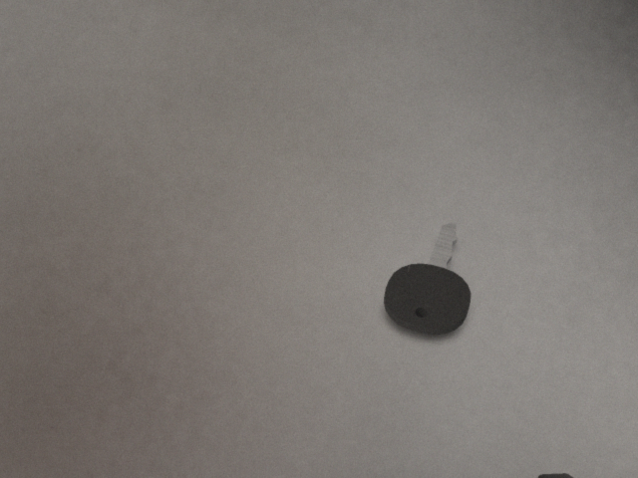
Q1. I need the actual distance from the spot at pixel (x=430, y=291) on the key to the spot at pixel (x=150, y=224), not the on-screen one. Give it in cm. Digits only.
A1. 10.2

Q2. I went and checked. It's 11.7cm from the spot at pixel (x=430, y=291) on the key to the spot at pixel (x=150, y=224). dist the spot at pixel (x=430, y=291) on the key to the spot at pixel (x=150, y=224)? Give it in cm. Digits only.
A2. 11.7

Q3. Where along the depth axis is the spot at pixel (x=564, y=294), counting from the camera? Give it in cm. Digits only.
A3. 25.4

